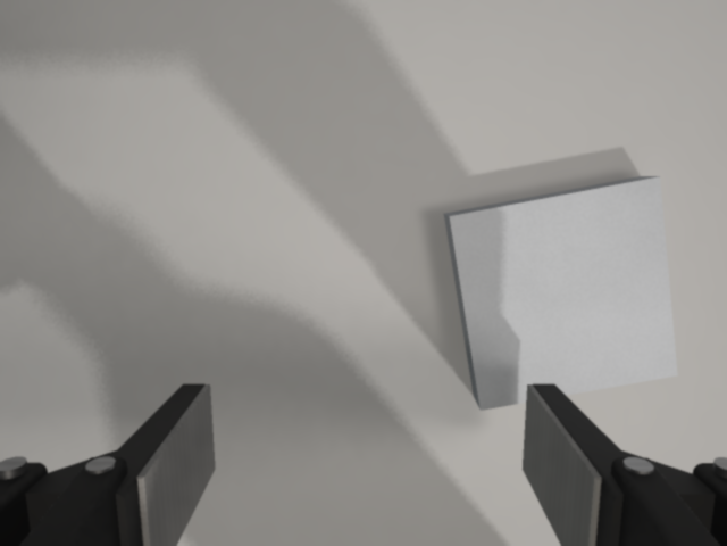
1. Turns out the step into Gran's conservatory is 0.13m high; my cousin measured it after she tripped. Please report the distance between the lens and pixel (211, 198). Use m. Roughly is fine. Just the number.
0.14
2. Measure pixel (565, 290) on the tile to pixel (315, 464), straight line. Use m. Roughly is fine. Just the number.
0.08
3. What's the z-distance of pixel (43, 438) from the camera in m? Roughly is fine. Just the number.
0.16
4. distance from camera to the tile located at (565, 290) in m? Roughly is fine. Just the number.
0.14
